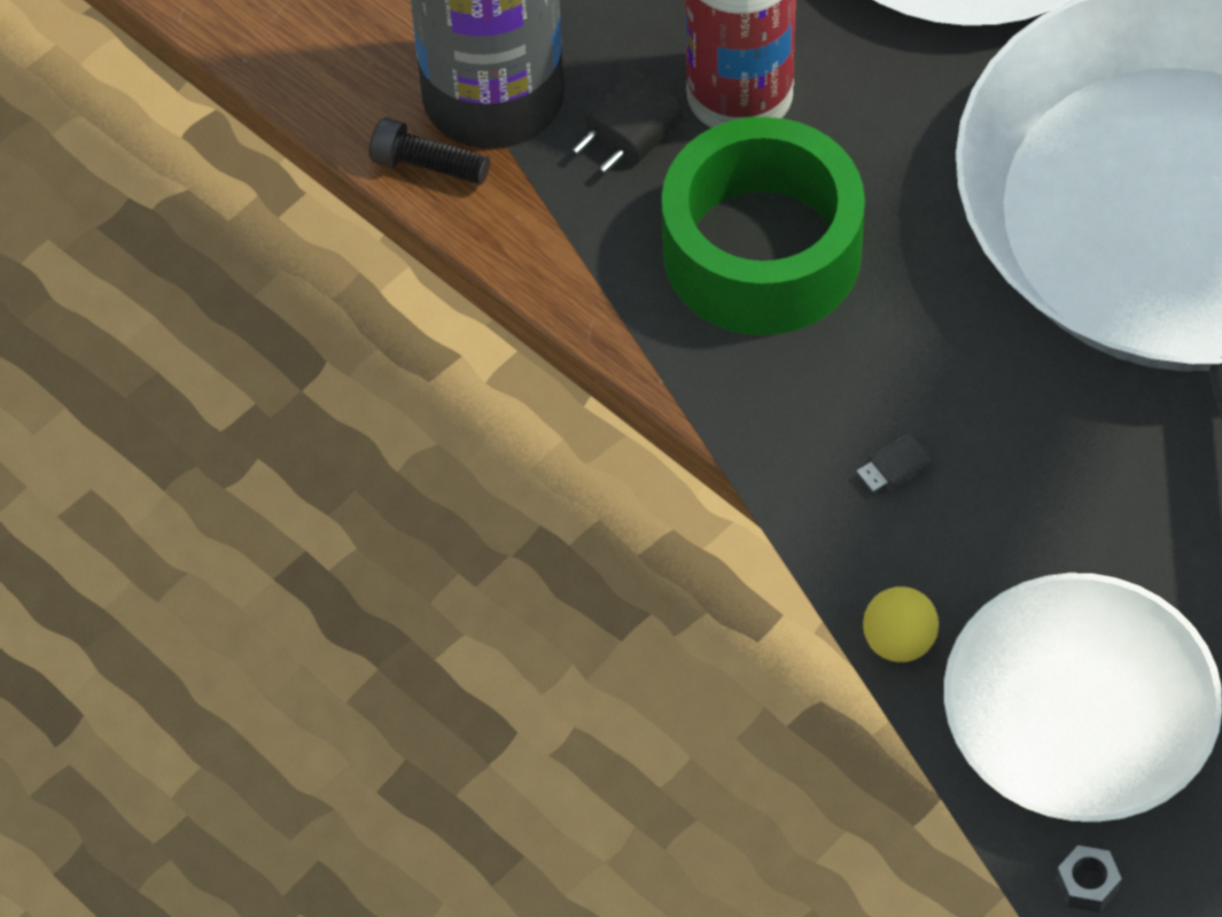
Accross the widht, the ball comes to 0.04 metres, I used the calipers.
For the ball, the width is 0.04 metres.
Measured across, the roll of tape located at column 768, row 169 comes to 0.11 metres.
